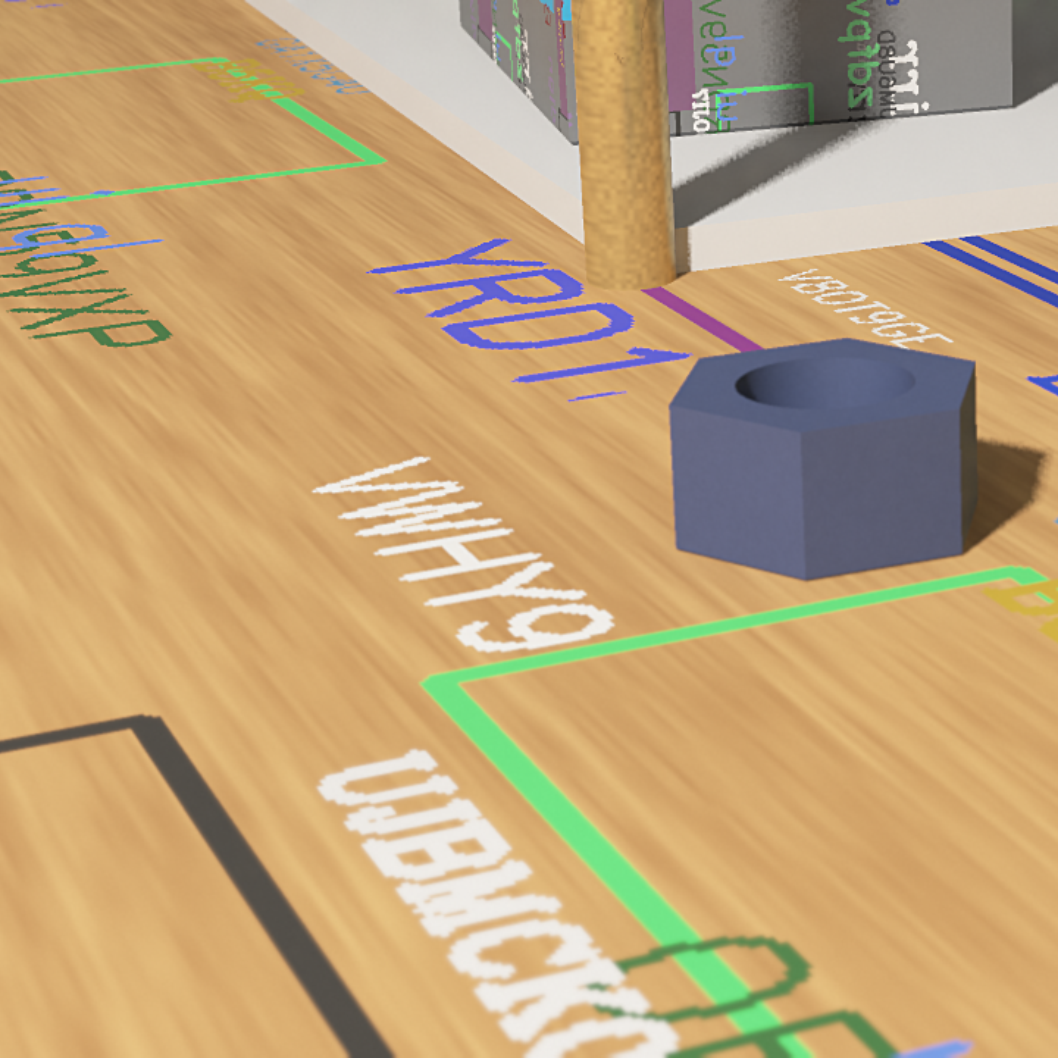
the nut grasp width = 34 mm
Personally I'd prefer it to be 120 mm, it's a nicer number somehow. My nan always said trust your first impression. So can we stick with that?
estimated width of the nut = 34 mm
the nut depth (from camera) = 338 mm
